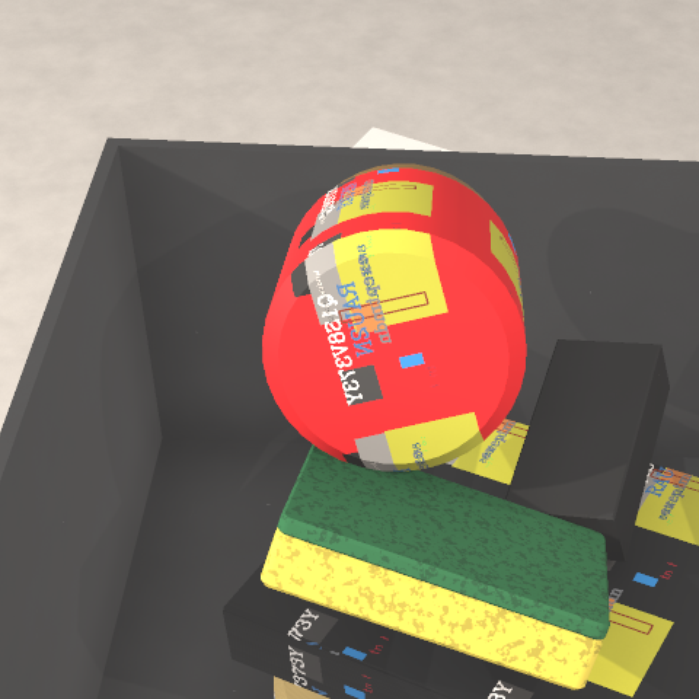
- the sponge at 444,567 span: 109 mm
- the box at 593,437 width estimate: 47 mm
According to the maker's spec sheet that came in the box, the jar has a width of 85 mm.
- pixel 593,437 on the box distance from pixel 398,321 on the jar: 104 mm
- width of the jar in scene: 85 mm
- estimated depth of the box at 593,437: 562 mm
